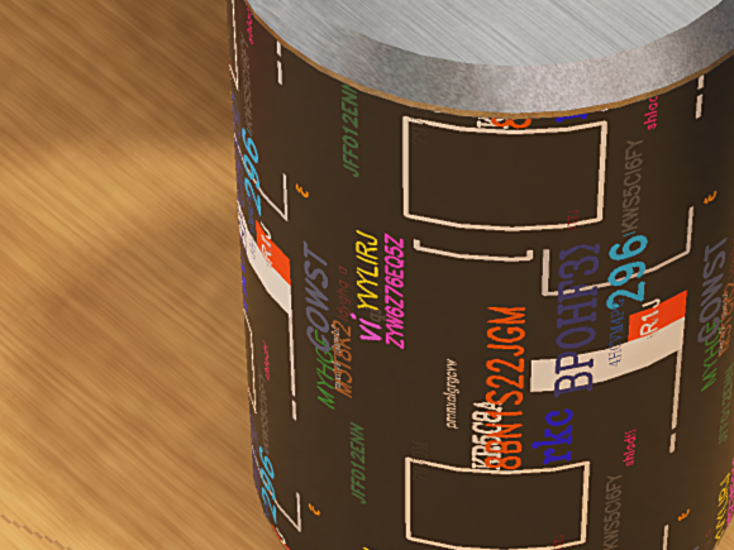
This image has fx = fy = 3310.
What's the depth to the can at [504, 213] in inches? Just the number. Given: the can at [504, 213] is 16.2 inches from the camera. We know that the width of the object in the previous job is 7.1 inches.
16.2

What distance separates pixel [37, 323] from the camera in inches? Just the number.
20.6

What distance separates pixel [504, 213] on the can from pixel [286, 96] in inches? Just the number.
1.2

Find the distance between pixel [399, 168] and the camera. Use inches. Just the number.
16.2

